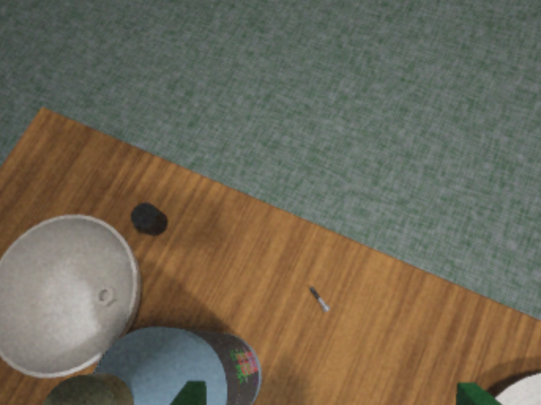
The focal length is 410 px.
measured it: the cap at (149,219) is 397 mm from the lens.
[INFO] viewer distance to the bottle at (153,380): 190 mm
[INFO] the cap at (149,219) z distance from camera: 397 mm
